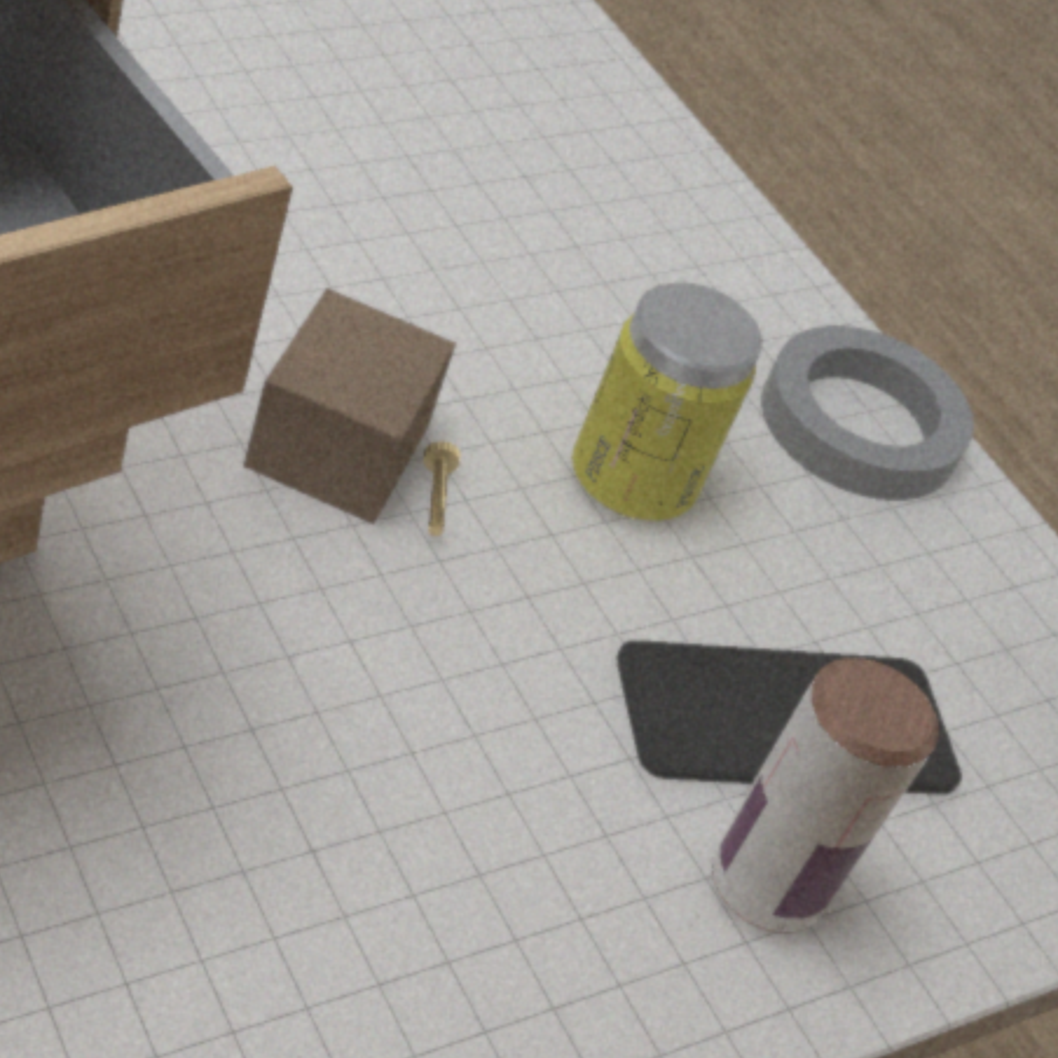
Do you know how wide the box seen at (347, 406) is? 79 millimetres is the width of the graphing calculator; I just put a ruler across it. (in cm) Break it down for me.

Depth: about 101.0 cm
Edges: (272, 370), (422, 437)
Size in pixels = sqrt((422 - 272)^2 + (437 - 370)^2) = 164 px
Focal length: about 2060 px
Actual size = depth * size in pixels / focal length = 101.0 * 164 / 2060 = 8.0 cm
